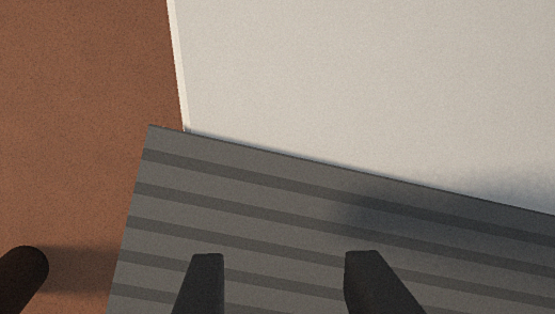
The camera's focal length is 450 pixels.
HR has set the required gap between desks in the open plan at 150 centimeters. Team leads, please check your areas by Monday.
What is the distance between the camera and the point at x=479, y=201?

Approximately 16 centimeters.

